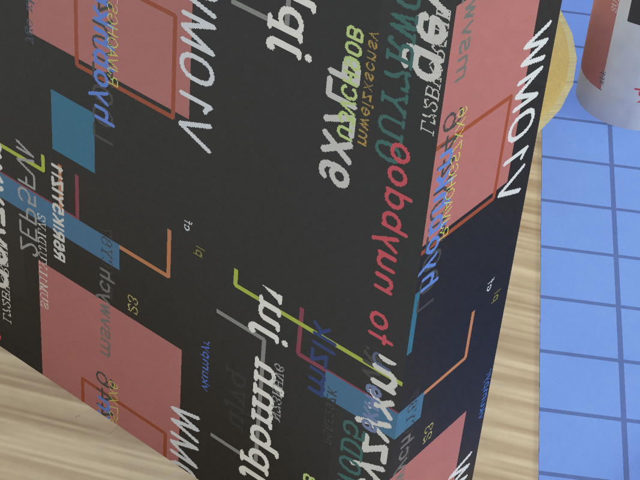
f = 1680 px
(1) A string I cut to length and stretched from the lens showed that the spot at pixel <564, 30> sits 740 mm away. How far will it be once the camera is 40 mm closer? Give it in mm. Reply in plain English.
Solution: That comes to 700 mm.
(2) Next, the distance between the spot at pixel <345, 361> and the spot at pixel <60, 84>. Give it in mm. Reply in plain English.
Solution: Straight line: 124 mm.
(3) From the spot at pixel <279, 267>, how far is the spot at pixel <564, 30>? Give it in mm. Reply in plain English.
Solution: Straight line: 292 mm.
